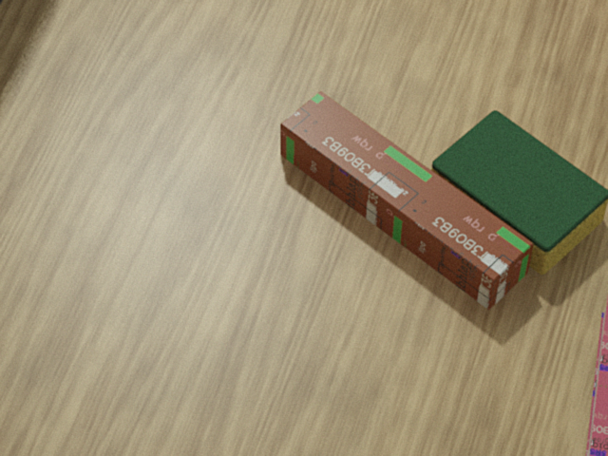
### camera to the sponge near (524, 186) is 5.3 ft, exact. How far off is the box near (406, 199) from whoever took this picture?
5.3 ft.

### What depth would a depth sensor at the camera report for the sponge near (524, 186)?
5.3 ft.

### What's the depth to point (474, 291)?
5.2 ft.

